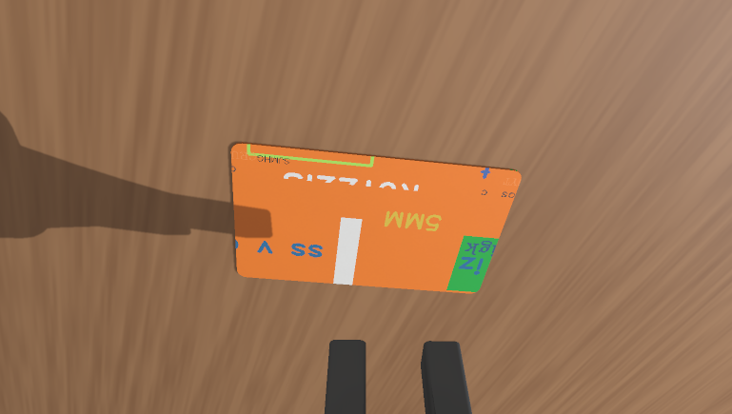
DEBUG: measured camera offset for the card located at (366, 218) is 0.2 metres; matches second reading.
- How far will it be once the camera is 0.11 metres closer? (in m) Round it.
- Going by the figure you gave, it's 0.09 metres.
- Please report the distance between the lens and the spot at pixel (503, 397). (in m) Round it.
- 0.28 metres.
